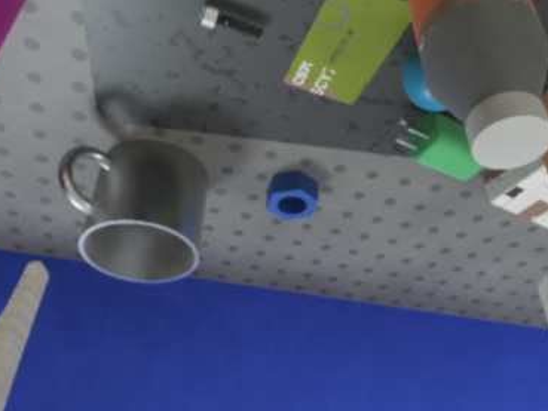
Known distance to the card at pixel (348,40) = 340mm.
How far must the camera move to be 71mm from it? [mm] 269
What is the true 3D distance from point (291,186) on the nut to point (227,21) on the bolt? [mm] 153
